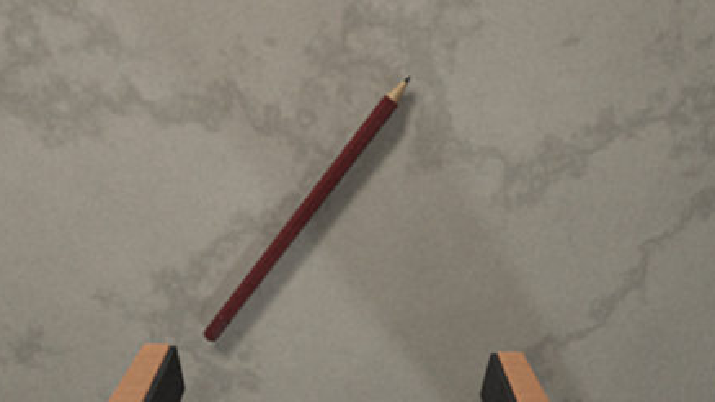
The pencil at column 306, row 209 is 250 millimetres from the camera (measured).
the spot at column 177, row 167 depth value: 243 millimetres
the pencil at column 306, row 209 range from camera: 250 millimetres
